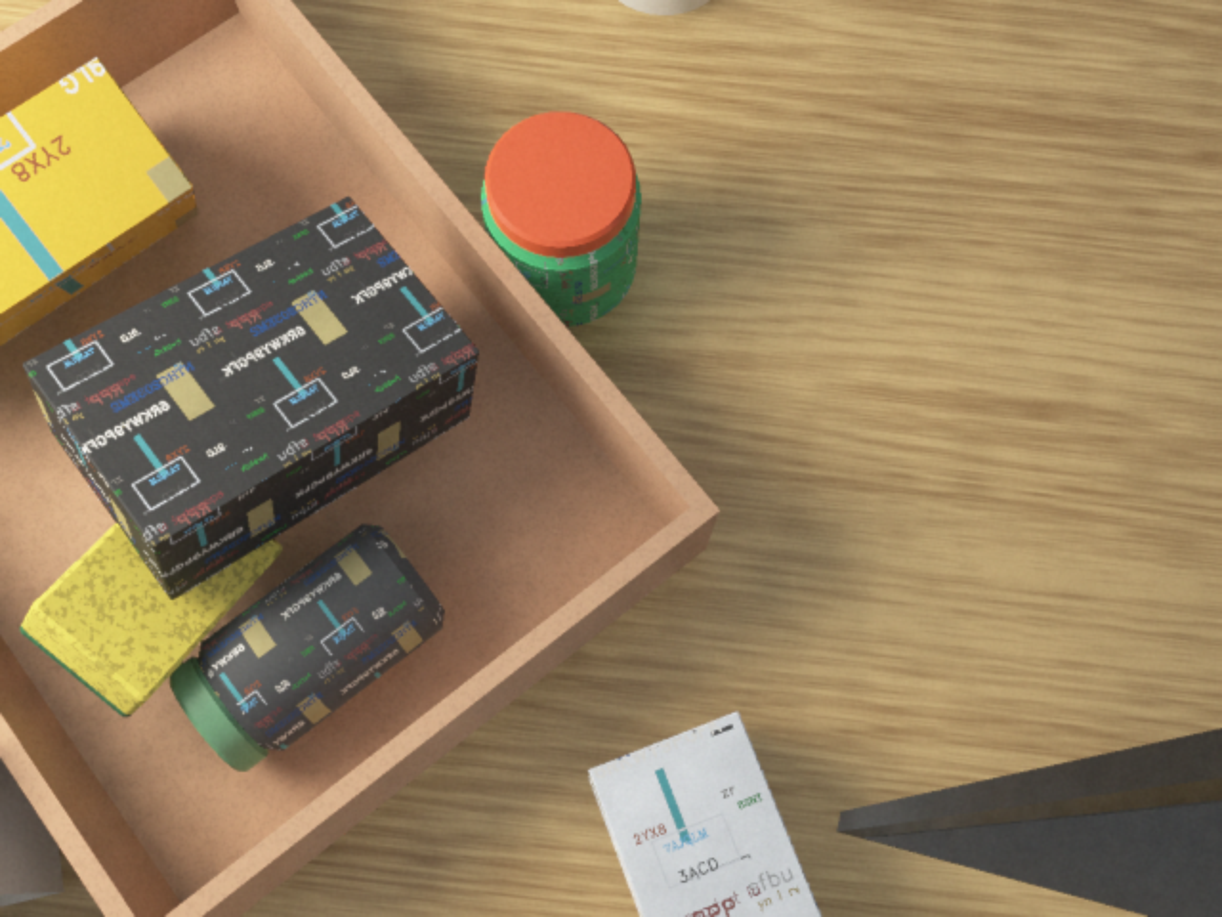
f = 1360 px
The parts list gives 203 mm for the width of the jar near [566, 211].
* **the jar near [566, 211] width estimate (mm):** 203
